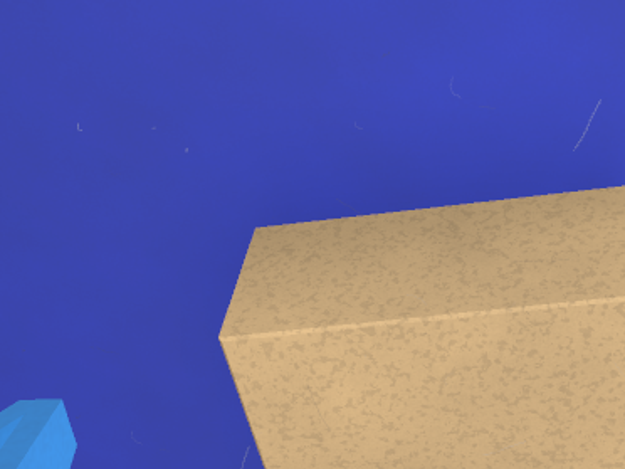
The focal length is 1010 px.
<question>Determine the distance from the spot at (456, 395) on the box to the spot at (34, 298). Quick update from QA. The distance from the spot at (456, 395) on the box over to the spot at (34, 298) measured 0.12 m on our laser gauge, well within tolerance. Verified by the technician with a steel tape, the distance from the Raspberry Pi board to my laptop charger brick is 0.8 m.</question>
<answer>0.12 m.</answer>
